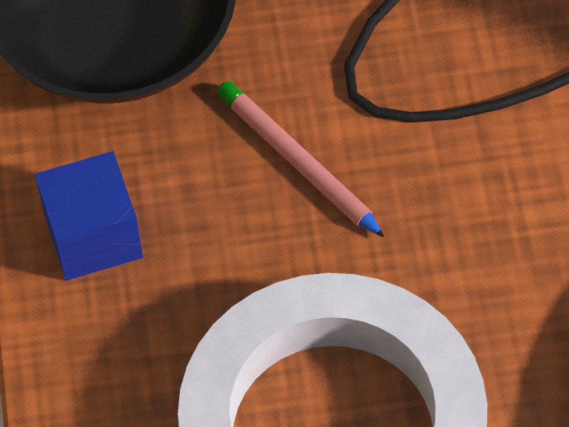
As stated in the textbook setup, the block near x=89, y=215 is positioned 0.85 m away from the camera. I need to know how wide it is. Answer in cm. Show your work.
Depth = 85.0 cm (given)
Endpoints: (48, 227), (131, 203)
Size in the image = sqrt((131 - 48)**2 + (227 - 203)**2) = 86 px
Focal length ~ 2220 px
Real size = depth * size in the image / focal length = 85.0 * 86 / 2220 = 3.3 cm
